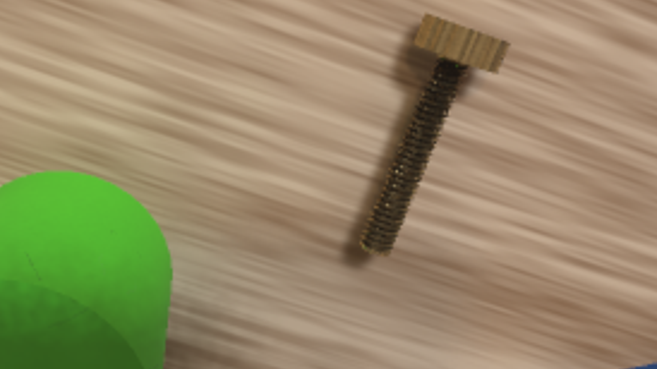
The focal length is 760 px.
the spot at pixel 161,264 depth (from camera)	10.7 centimetres
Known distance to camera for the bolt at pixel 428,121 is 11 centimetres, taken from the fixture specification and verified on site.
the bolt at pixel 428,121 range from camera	11 centimetres
